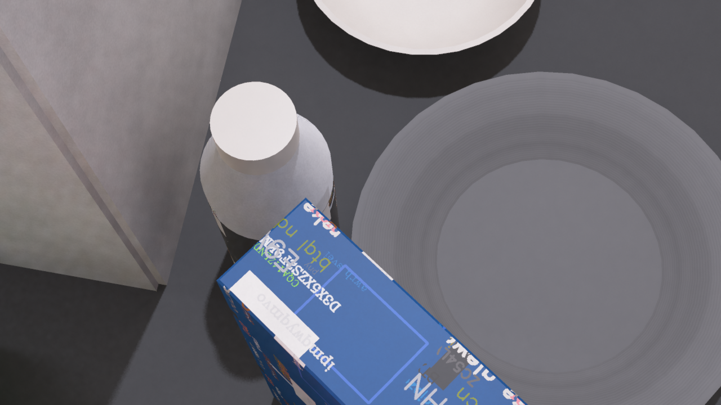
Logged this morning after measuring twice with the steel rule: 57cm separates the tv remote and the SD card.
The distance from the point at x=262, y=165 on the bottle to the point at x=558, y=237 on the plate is 17.4cm.
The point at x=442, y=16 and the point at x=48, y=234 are 21.9cm apart.
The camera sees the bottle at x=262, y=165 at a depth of 37.7cm.
